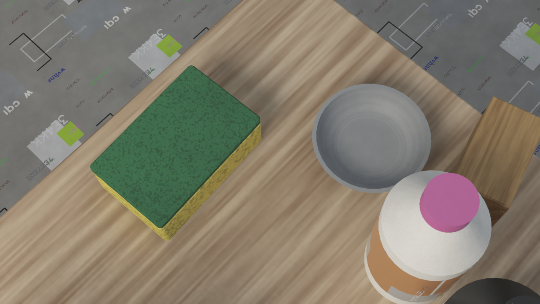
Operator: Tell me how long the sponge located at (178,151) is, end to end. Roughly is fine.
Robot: It's about 0.11 meters long.
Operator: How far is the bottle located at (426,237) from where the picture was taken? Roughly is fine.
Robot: It's roughly 0.42 meters from the lens.
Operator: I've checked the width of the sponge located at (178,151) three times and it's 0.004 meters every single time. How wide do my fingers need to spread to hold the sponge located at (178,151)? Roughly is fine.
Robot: It looks closer to 0.08 meters, so I'd double-check that 0.004 meters.
